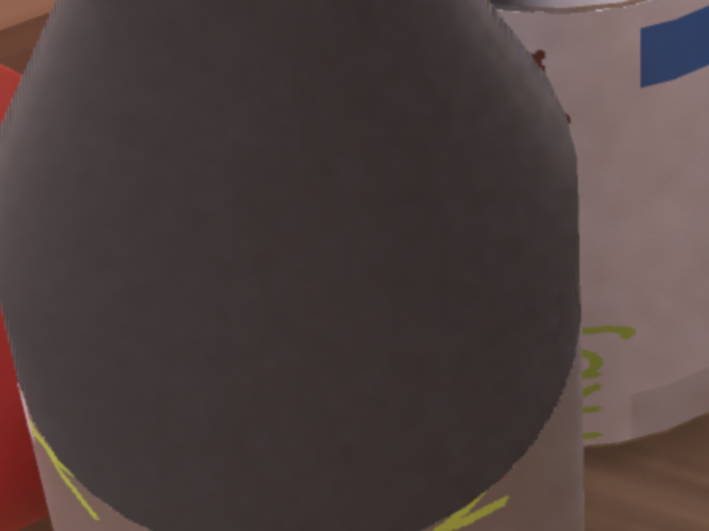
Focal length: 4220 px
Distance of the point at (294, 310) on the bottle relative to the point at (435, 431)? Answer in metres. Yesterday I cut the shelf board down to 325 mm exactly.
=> approx. 0.024 m
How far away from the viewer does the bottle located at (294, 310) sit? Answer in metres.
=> approx. 0.399 m
